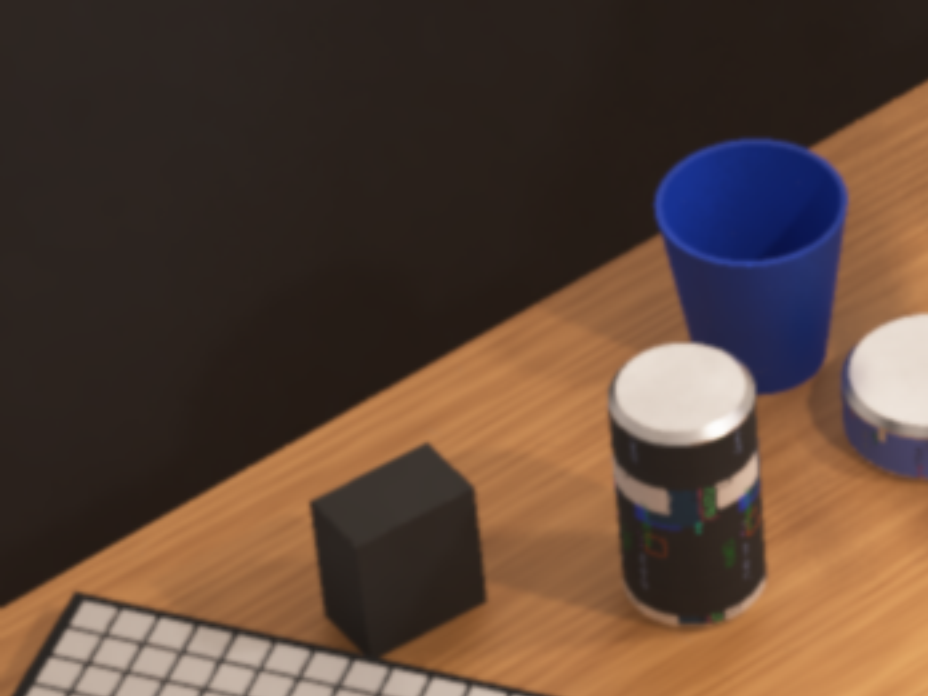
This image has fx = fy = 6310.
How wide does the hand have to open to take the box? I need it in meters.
~0.08 metres.

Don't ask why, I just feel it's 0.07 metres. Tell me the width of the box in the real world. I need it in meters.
~0.08 metres.

